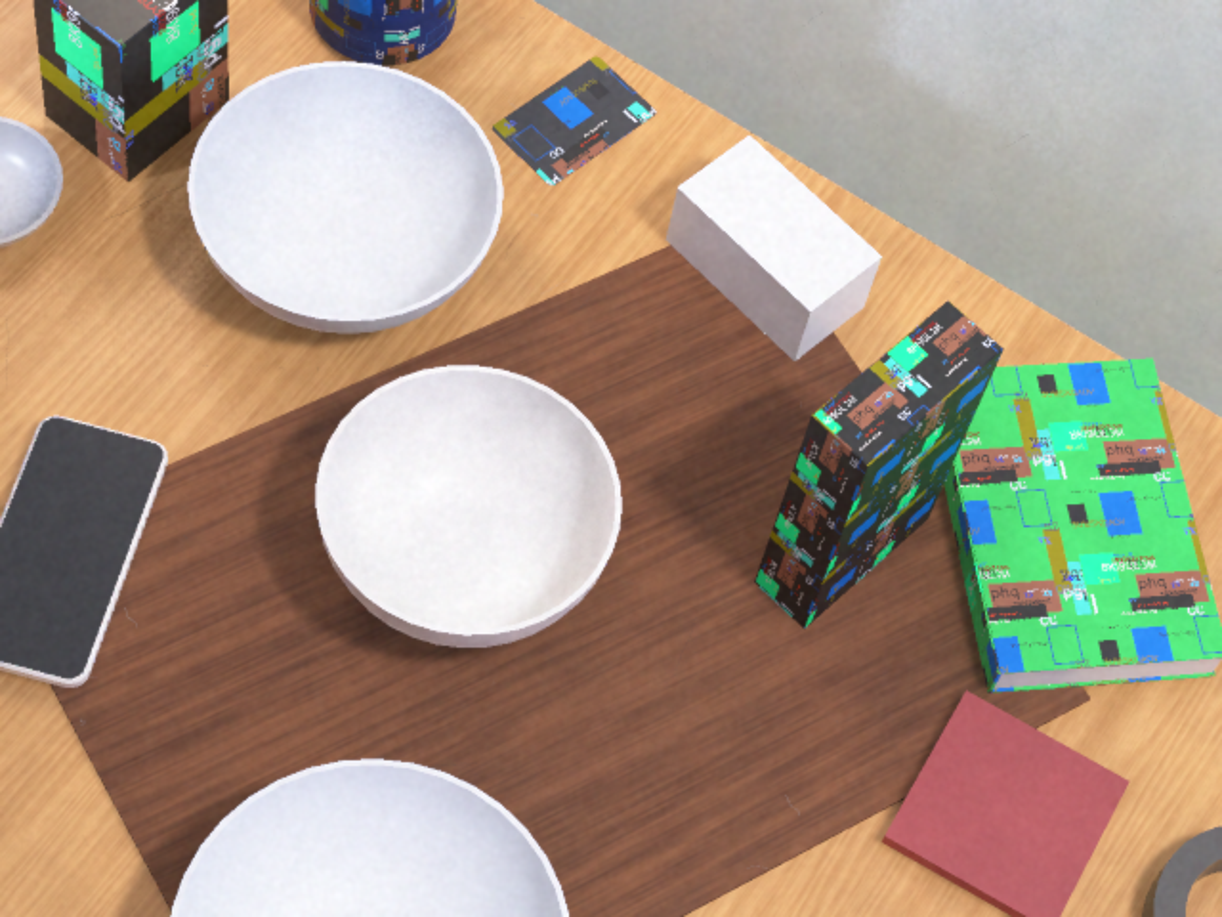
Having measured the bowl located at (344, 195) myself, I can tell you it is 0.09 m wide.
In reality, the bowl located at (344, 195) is 0.09 m wide.
